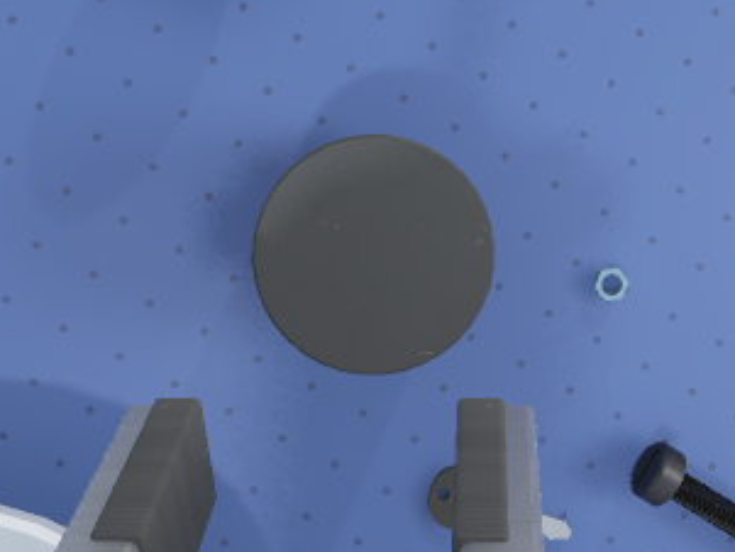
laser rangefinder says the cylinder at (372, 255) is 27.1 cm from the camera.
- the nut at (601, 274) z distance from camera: 34 cm
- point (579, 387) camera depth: 35.1 cm
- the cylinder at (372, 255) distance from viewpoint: 27.1 cm
